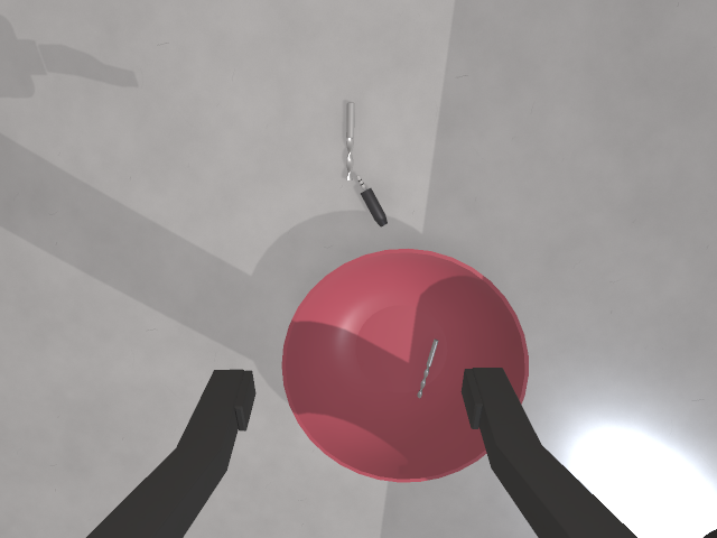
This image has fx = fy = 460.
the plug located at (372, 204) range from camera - 38.2 cm
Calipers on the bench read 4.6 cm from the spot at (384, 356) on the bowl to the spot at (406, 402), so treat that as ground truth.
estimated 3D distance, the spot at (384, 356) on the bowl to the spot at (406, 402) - 4.6 cm
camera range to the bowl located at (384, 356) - 40.7 cm
